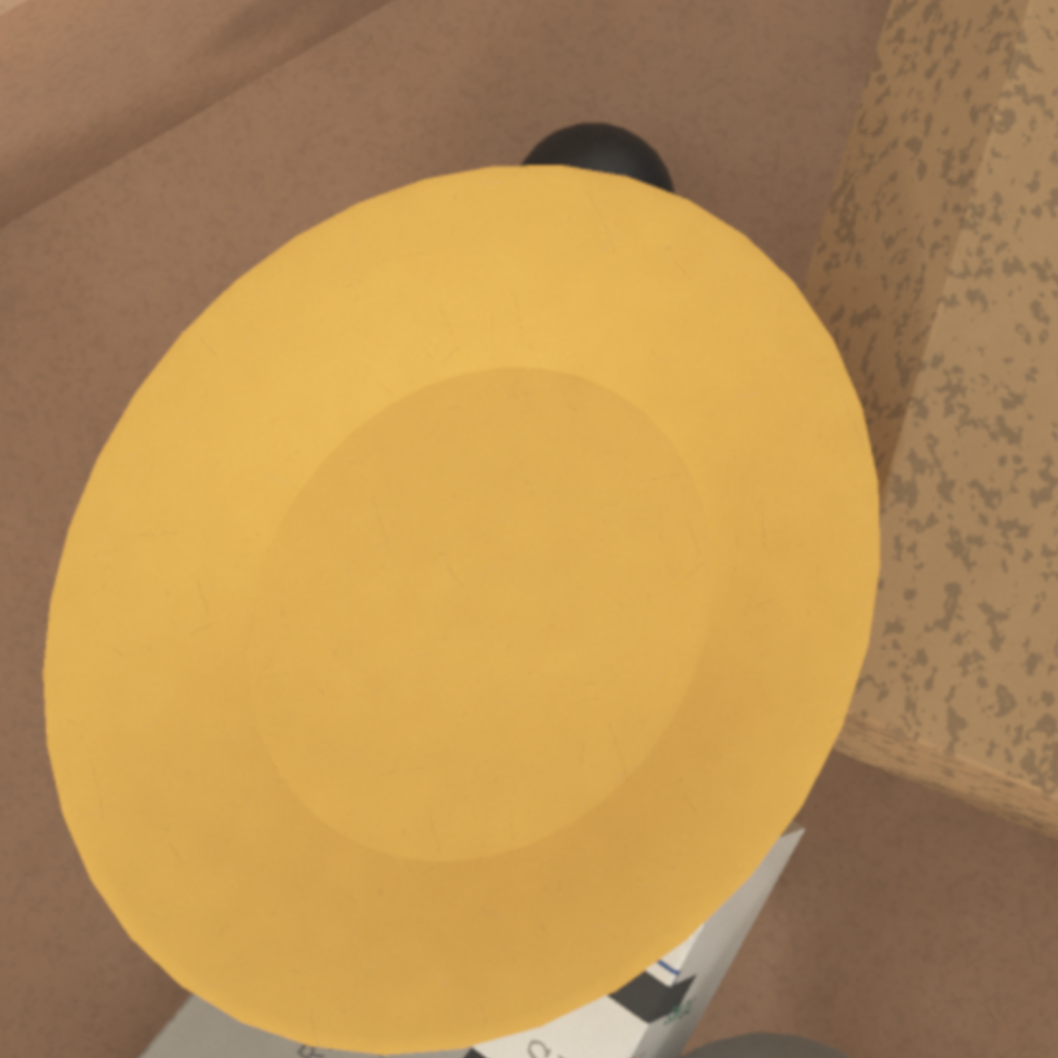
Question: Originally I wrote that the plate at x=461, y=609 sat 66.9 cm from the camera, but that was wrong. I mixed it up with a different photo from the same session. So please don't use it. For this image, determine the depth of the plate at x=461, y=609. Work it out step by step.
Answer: Physical size ≈ 18.4 cm
Edges: (132, 938), (791, 280)
Size in the image = √((791 − 132)² + (938 − 280)²) = 931 px
Focal length ≈ 3130 px
Depth = focal length × physical size ÷ size in the image = 3130 × 18.4 ÷ 931 = 61.9 cm
